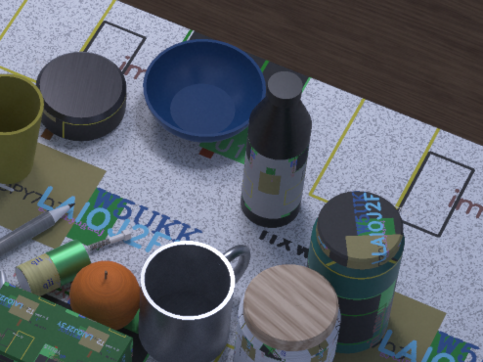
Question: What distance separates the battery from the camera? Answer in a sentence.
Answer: It's about 7 ft away.

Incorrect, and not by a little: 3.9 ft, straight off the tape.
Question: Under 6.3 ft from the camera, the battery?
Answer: yes

